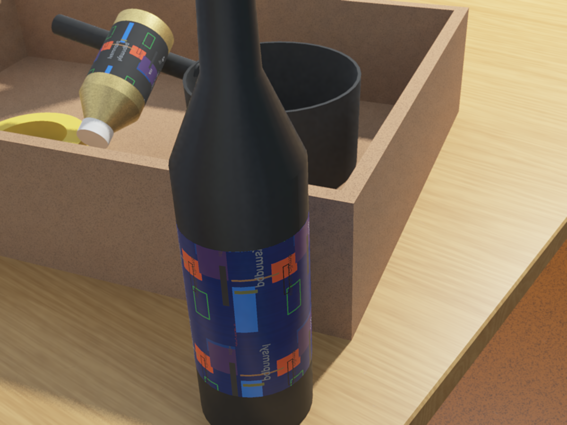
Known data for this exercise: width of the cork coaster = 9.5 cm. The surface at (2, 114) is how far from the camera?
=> 90.3 cm.
